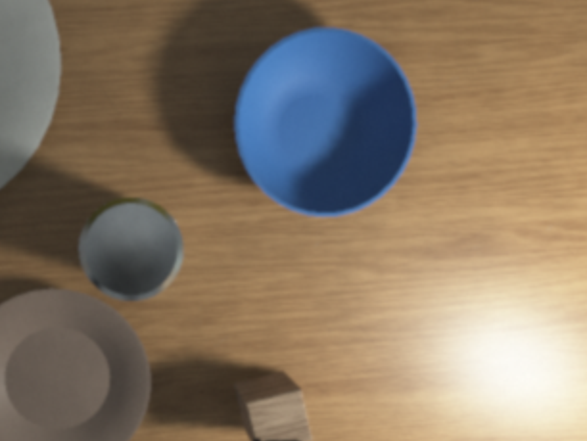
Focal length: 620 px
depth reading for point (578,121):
23.3 inches
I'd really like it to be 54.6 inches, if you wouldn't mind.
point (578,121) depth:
23.3 inches
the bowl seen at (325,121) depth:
21 inches
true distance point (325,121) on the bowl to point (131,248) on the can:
8.7 inches
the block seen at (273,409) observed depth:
18.3 inches
